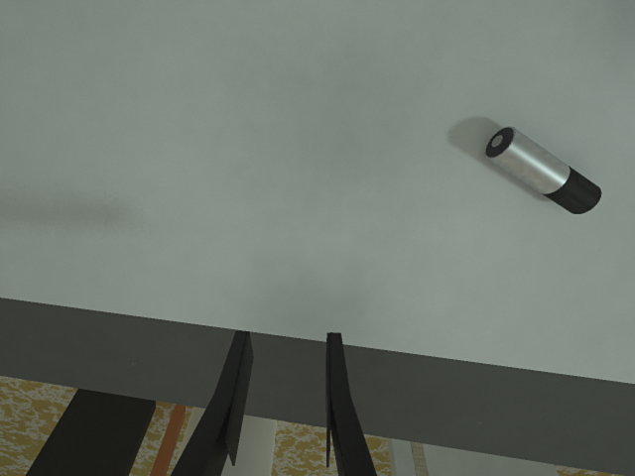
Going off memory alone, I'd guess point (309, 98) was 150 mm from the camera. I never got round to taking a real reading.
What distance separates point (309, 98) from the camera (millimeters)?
Around 143 mm.
